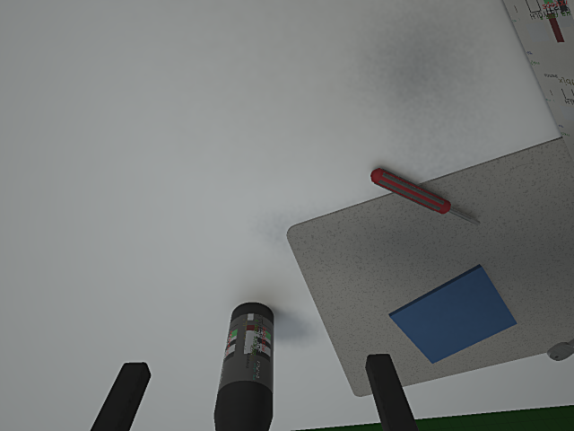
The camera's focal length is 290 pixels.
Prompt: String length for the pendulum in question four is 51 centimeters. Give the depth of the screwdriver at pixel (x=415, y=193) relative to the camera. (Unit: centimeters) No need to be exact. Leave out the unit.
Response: 22

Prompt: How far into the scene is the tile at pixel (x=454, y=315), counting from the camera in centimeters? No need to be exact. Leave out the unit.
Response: 29

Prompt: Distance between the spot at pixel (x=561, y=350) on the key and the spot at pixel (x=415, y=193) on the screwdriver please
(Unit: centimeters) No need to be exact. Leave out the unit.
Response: 28

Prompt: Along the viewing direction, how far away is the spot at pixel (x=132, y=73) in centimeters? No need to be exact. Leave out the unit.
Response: 19

